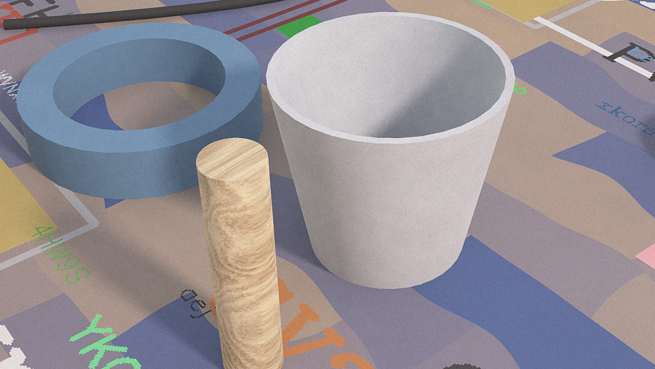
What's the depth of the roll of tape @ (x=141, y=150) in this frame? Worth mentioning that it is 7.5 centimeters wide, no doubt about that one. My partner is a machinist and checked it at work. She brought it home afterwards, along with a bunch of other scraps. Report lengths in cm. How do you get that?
Physical size ≈ 7.5 cm (your figure)
Opposite edges: (21, 124), (262, 97)
Size in pixels = sqrt((262 - 21)^2 + (124 - 97)^2) = 243 px
Focal length ≈ 960 px
Depth = focal length * physical size / size in pixels = 960 * 7.5 / 243 = 29.6 cm
